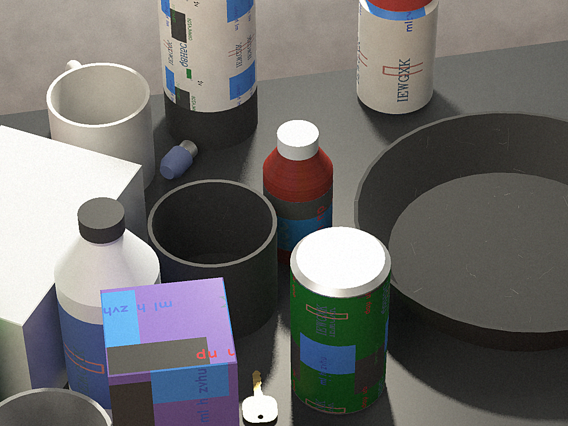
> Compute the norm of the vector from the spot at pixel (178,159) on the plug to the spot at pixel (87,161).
0.138 meters
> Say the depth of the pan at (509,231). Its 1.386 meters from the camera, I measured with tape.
1.386 meters
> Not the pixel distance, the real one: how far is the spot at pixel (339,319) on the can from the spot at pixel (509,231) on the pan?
0.258 meters
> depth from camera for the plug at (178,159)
1.43 meters
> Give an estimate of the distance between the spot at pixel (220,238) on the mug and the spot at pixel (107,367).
0.361 meters
